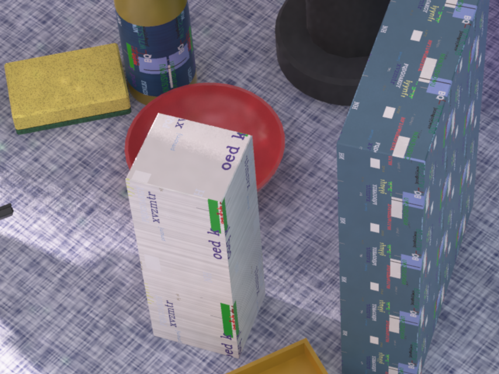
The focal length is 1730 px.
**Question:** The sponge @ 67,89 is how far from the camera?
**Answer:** 59.8 in

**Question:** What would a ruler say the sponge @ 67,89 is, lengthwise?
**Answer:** 4 in

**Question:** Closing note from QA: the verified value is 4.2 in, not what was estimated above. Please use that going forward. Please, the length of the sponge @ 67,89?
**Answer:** 4.2 in

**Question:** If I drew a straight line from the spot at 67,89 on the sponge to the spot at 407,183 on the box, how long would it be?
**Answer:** 19.4 in

